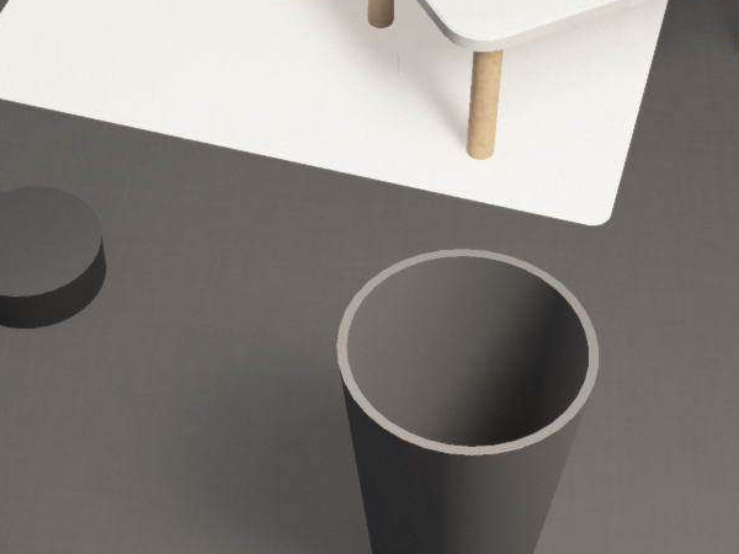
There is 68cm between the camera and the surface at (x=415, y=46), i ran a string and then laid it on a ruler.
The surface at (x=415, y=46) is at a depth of 68cm.
